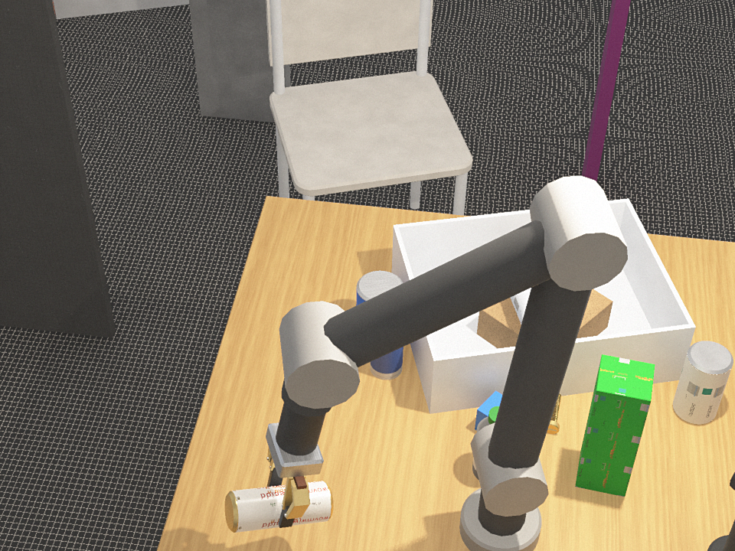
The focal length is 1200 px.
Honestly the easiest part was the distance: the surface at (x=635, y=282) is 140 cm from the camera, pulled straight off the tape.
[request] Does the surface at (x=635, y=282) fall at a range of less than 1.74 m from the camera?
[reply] yes
